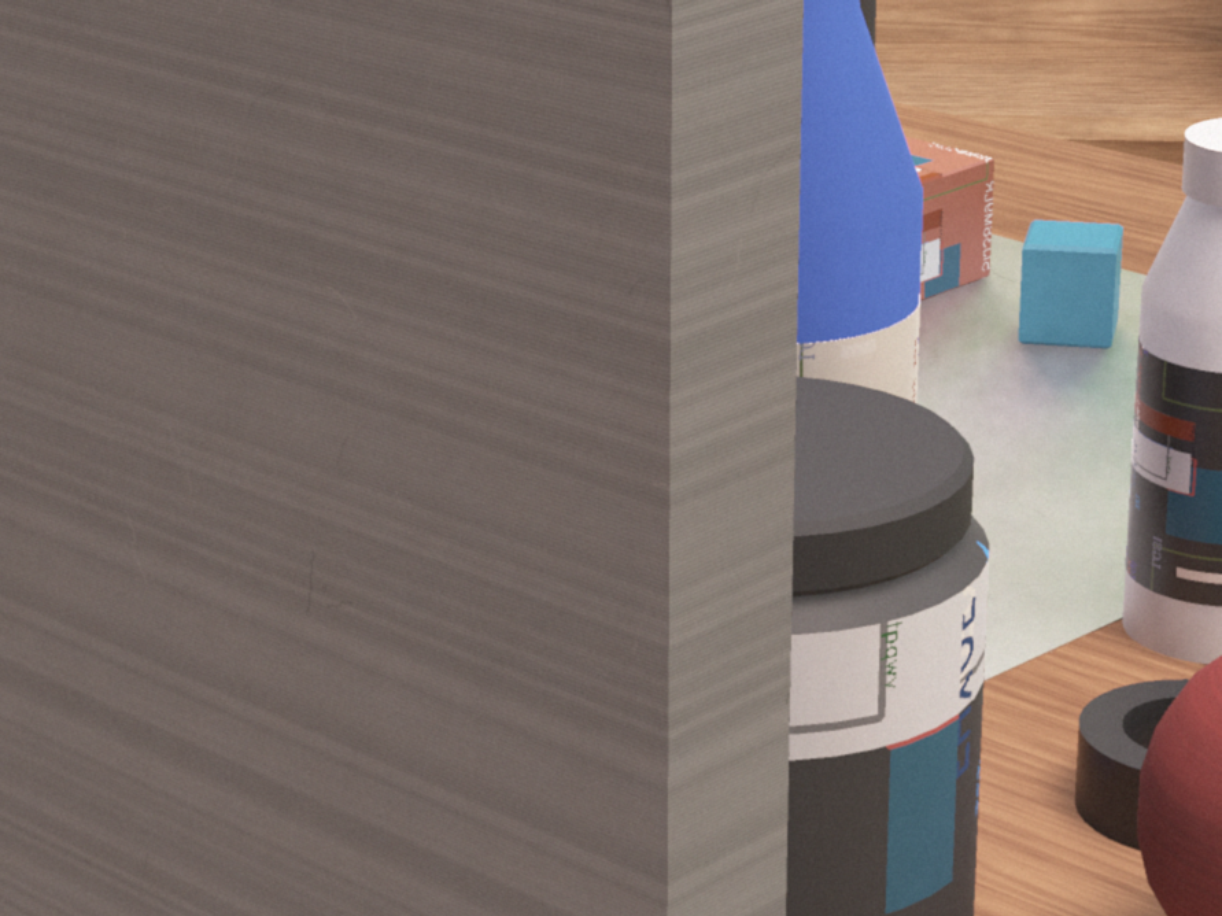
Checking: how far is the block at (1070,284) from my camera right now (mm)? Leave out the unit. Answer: 1053
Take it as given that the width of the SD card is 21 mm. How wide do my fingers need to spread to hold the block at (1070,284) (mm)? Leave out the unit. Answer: 28
